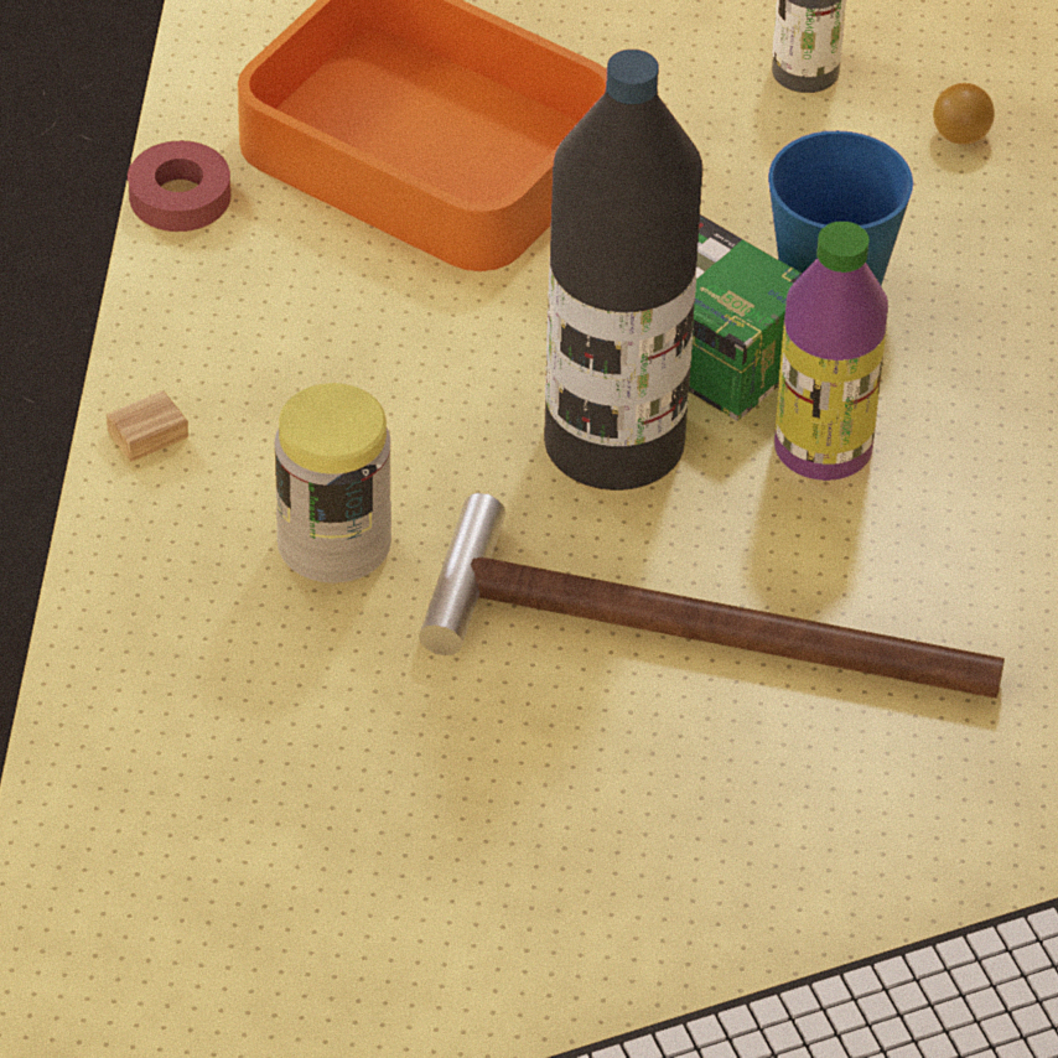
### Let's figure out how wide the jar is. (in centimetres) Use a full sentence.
The physical width of the jar comes out to 7 cm.

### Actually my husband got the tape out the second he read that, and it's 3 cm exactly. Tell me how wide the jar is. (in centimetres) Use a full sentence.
The physical width of the jar comes out to 3 cm.

